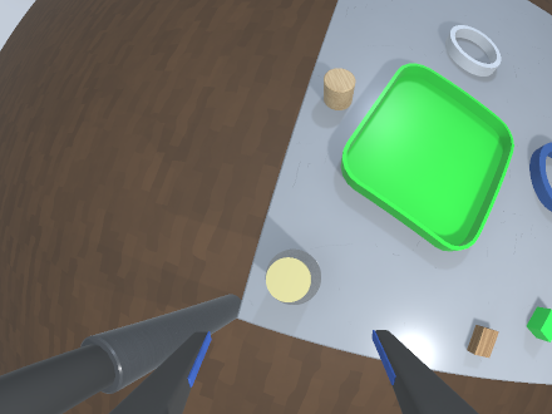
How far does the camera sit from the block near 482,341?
About 233 millimeters.
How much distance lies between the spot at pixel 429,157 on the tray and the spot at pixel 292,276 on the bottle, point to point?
About 242 millimeters.
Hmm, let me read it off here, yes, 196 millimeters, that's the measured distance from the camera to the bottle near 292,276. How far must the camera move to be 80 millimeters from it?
116 millimeters.
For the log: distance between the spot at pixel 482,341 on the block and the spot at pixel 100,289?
About 1437 millimeters.
